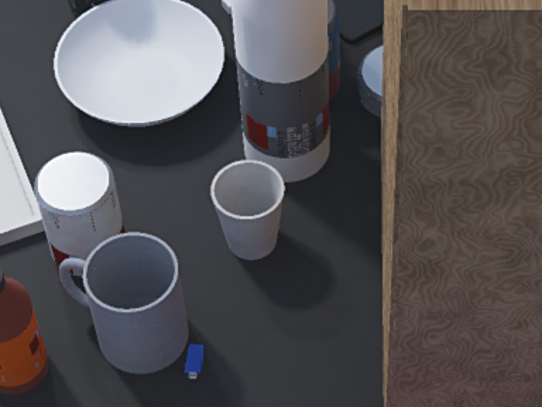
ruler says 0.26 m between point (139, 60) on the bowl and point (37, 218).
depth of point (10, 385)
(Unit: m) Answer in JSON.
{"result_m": 1.6}
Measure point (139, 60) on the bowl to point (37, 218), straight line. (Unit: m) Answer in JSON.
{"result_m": 0.26}
